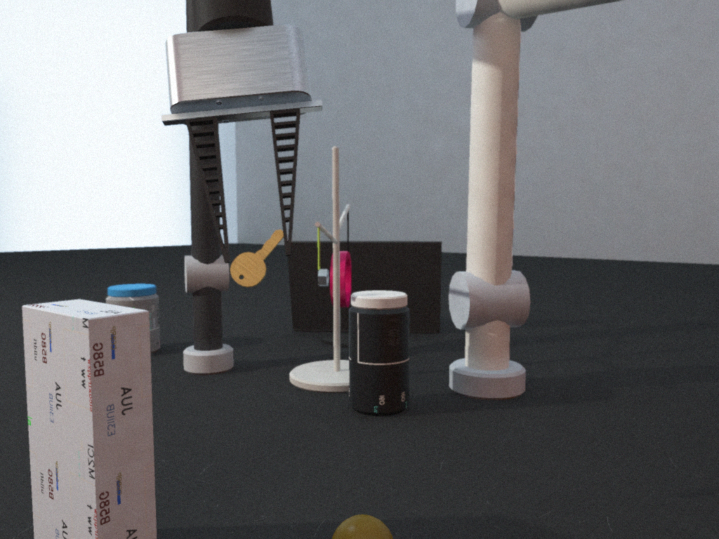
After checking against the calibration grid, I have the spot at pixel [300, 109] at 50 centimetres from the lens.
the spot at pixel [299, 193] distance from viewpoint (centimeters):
531
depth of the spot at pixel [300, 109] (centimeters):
50
